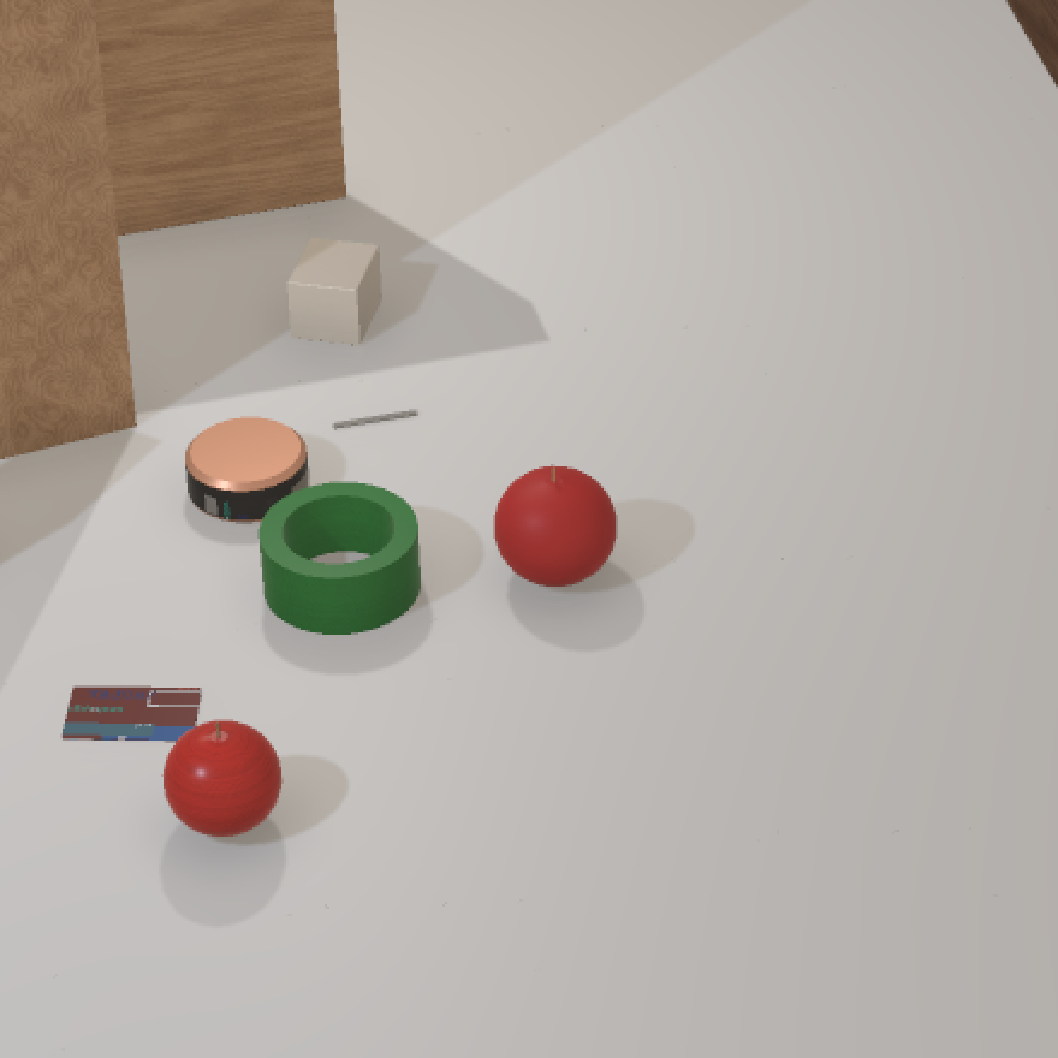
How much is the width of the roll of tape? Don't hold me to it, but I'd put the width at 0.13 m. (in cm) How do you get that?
Depth ≈ 286.5 cm
Edge pixels: (260, 557), (419, 557)
Size in pixels = 419 - 260 = 159 px
Focal length ≈ 4300 px
Actual size = depth × size in pixels / focal length = 286.5 × 159 / 4300 = 10.6 cm
